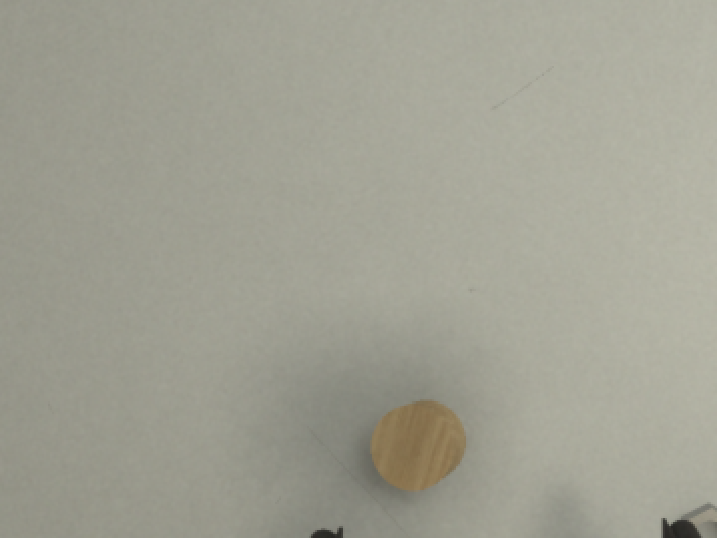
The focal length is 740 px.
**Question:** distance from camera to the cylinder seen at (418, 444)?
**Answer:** 10.7in

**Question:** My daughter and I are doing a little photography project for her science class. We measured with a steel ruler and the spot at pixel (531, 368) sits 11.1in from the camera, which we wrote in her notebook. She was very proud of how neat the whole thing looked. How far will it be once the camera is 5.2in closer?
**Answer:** 5.9in

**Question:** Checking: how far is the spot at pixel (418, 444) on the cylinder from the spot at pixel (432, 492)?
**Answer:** 1.2in

